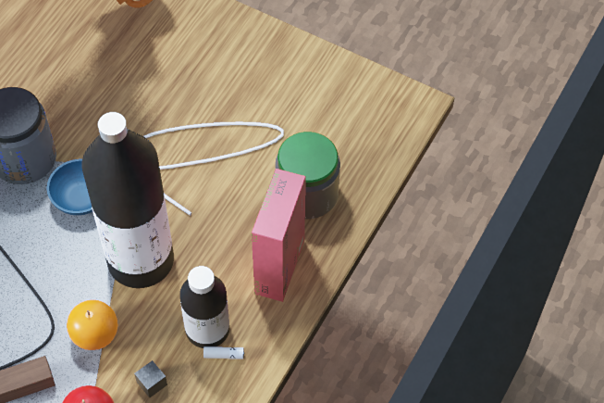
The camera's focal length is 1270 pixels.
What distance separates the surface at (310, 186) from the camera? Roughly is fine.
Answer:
1.6 metres
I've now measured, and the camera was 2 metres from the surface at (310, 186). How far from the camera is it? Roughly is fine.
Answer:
2 metres
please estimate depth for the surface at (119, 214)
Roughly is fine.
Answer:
1.8 metres
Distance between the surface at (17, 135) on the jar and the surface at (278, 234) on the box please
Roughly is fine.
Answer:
0.5 metres
